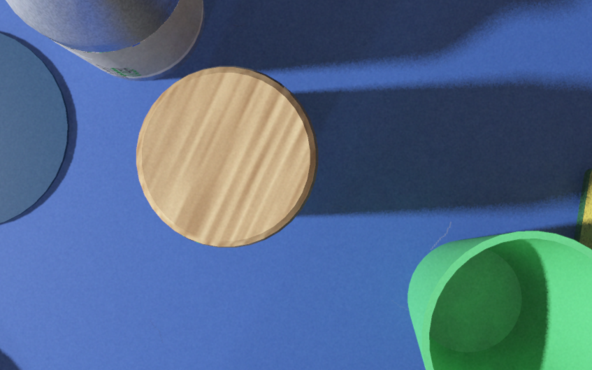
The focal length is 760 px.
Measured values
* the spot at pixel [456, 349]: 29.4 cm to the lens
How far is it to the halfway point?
14.7 cm
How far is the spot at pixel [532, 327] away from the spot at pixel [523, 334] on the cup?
0.5 cm
